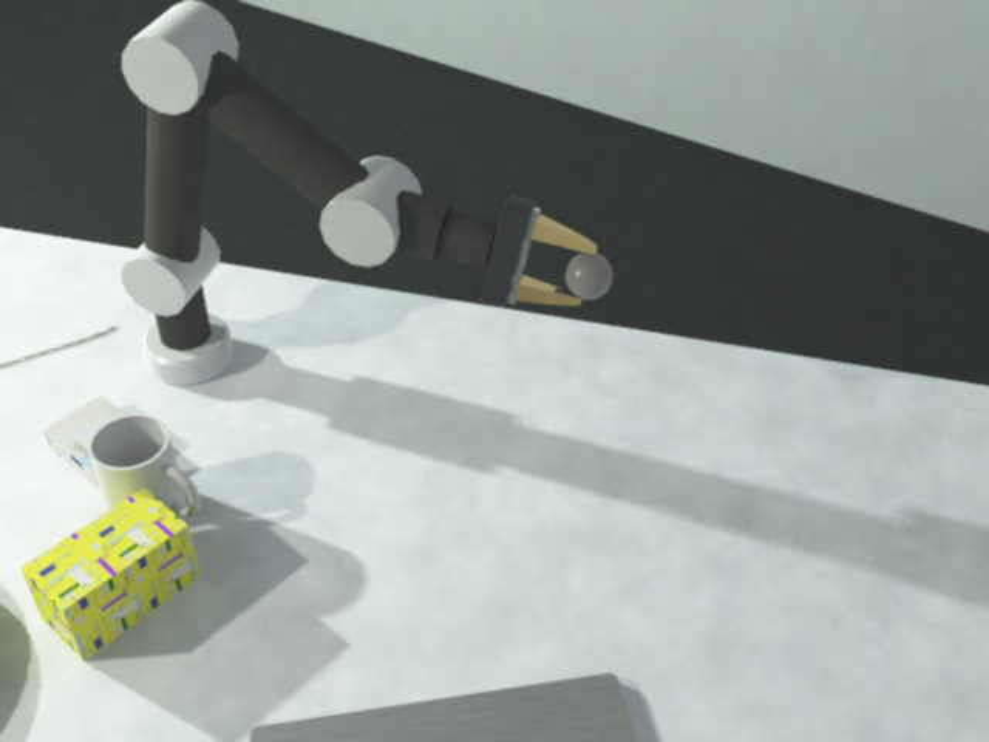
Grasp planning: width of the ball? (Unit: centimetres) 4 cm
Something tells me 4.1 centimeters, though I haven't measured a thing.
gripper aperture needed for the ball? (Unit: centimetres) 4 cm
